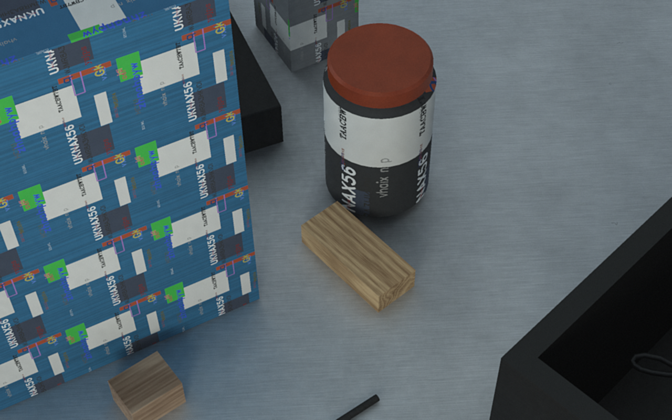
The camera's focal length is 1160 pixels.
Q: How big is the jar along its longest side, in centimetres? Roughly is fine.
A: 14 cm
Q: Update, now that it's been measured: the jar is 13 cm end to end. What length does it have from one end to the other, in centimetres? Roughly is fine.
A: 13 cm
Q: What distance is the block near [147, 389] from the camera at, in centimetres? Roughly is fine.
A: 68 cm
